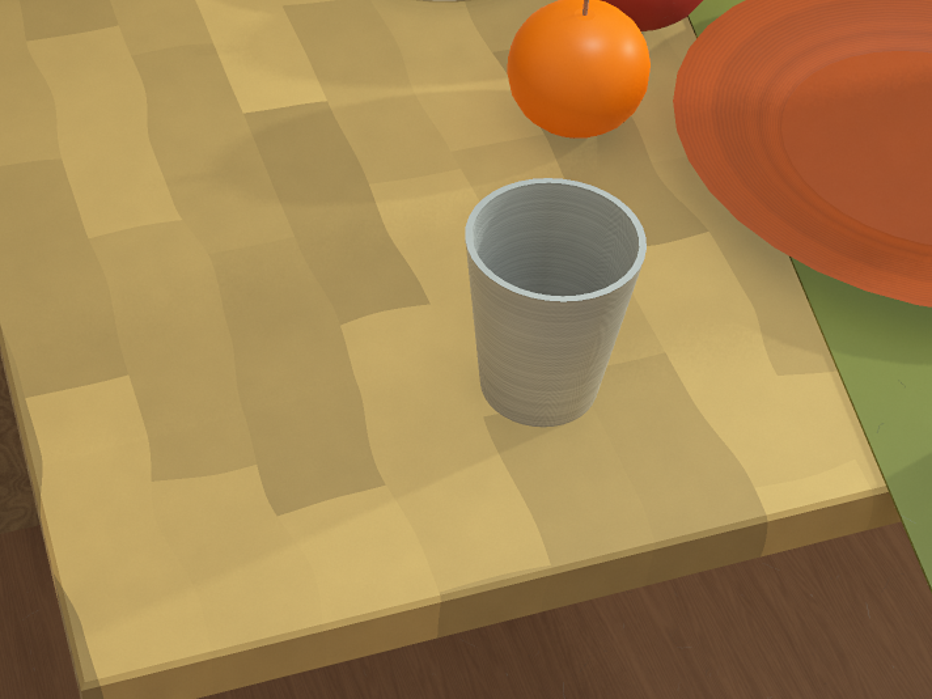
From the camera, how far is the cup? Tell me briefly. 0.812 m from the camera.
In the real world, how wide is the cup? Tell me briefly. I'd say 0.066 m.
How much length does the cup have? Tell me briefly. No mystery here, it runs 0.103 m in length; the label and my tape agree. 0.103 m, going by the figure you gave.
